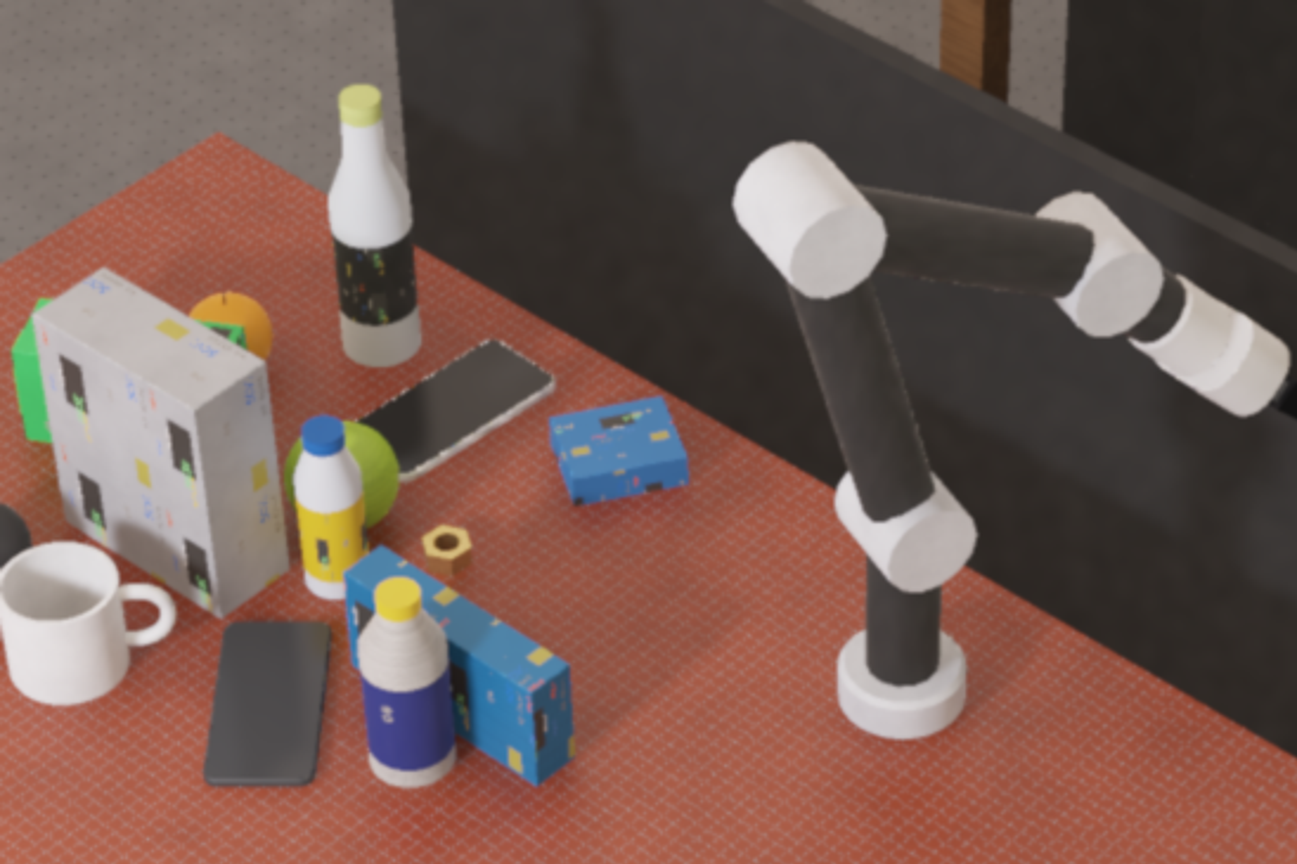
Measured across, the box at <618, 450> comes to 9 centimeters.
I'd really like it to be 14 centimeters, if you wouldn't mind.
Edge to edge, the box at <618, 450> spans 9 centimeters.
